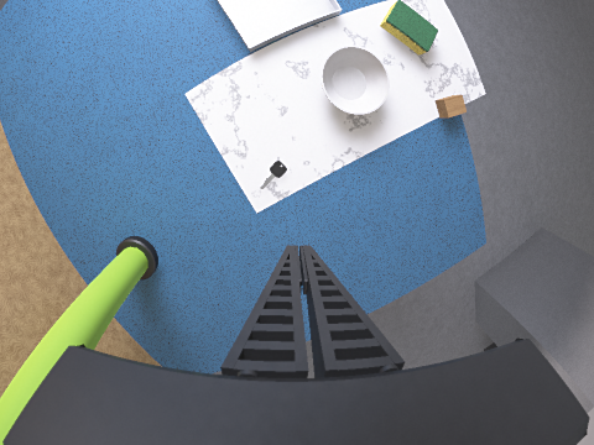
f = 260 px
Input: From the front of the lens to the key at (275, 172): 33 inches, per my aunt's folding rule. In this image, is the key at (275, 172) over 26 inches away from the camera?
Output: yes
